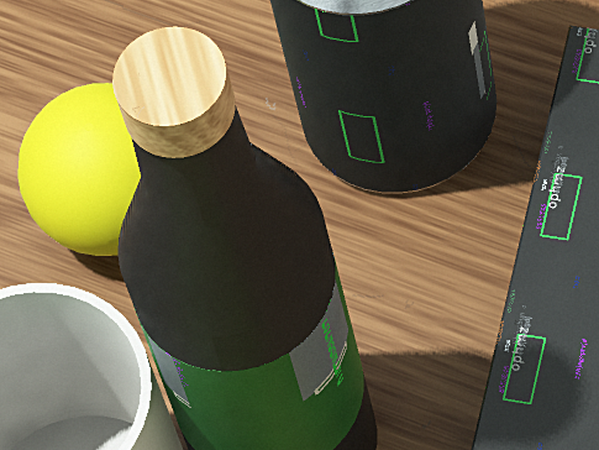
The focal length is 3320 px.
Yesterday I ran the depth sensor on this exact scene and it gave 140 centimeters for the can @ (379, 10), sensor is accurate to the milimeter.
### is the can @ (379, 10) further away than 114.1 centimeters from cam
yes

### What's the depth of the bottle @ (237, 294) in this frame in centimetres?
about 129.2 centimeters

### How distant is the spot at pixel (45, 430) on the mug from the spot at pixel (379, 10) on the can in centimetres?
about 25.9 centimeters

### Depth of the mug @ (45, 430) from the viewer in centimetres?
about 150.6 centimeters

